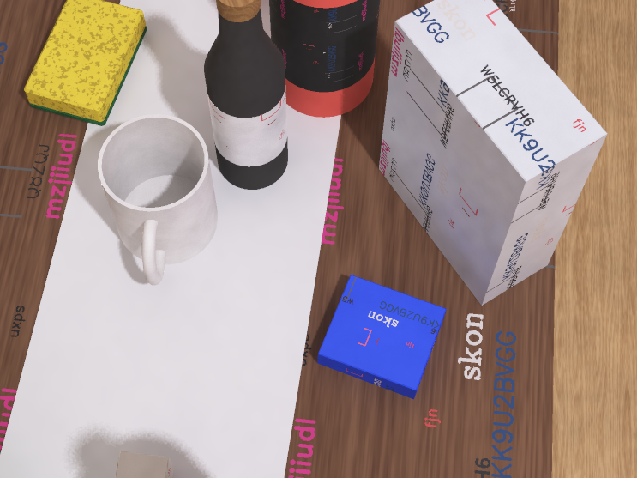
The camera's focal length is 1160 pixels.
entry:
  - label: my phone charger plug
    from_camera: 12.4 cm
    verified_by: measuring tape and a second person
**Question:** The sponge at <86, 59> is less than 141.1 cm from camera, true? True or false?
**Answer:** true

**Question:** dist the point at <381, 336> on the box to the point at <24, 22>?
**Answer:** 44.2 cm

